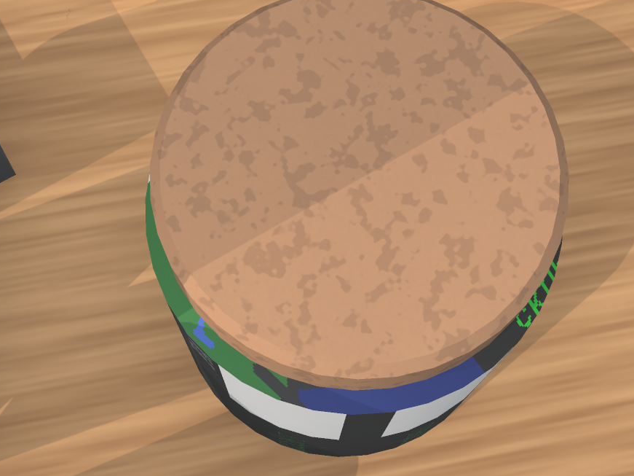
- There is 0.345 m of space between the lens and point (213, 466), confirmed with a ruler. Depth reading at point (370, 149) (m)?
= 0.244
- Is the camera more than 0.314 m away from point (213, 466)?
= yes
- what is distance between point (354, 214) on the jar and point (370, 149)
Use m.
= 0.016
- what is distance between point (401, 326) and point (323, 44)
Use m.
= 0.07
